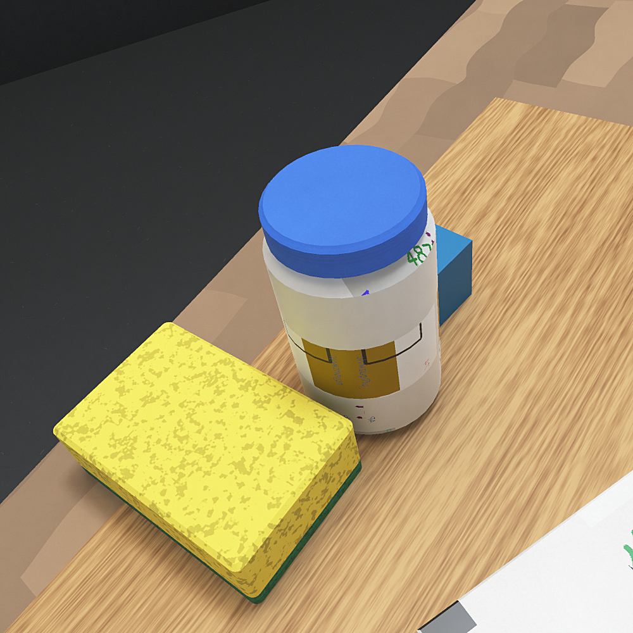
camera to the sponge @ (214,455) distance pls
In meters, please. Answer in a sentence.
It's about 0.261 meters away.
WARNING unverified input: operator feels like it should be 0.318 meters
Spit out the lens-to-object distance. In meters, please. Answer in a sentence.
The sponge @ (214,455) sits about 0.261 meters away.
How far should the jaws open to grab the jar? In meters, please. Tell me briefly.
0.061 meters wide.
